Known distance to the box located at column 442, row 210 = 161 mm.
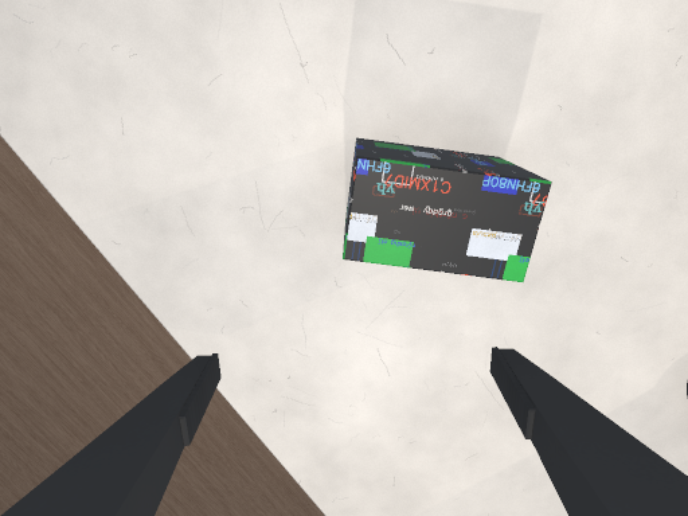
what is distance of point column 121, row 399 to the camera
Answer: The depth is 1118 mm.
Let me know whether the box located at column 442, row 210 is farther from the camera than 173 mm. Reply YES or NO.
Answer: NO
